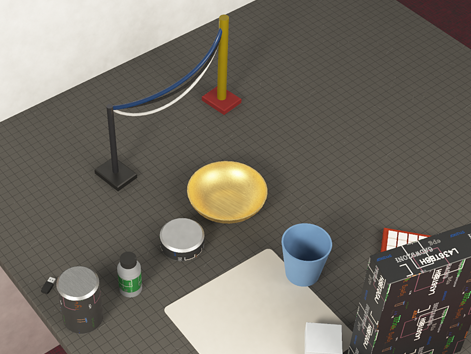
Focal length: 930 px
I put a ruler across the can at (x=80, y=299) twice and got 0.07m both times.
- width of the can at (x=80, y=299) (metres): 0.07
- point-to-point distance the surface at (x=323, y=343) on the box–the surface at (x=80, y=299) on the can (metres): 0.41
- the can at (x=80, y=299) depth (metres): 1.53
